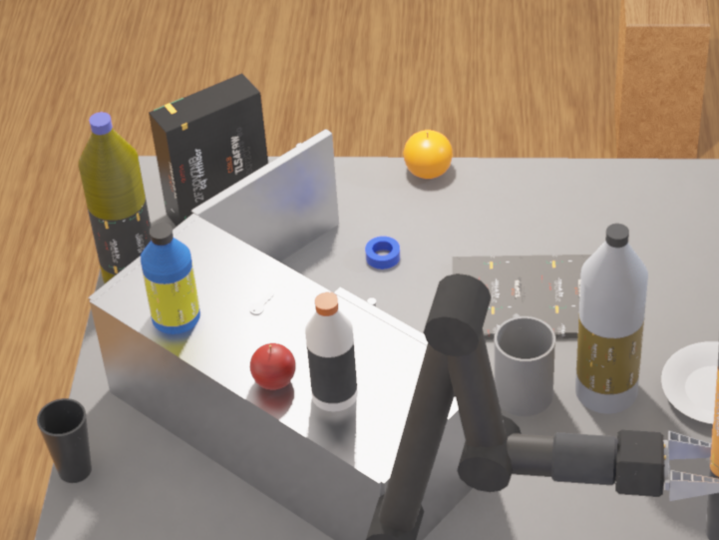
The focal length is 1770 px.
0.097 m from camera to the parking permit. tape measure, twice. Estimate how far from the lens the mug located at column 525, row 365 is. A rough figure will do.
2.4 m.
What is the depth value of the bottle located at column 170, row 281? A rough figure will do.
2.3 m.
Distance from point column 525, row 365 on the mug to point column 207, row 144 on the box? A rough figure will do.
0.6 m.
